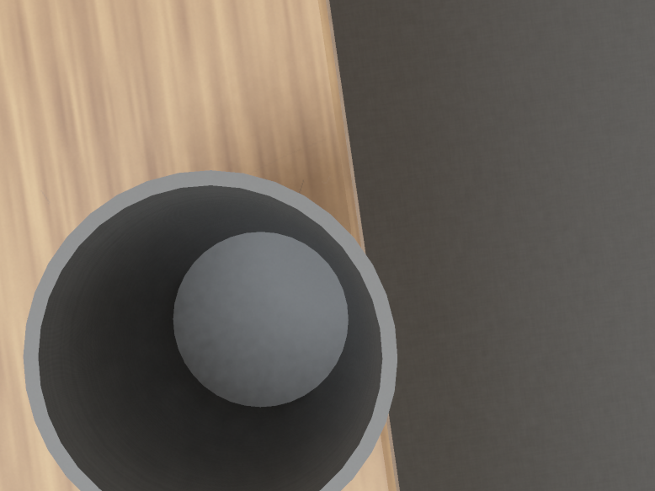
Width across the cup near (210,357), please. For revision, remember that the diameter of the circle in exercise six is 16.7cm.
Looks like 7.4cm.
